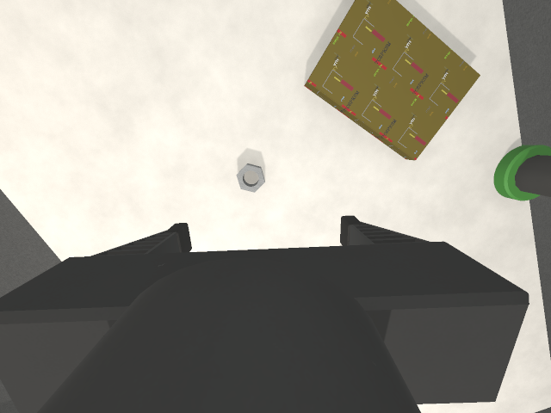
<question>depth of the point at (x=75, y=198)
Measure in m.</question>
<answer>0.356</answer>
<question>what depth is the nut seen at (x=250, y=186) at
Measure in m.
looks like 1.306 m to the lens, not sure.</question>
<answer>0.346</answer>
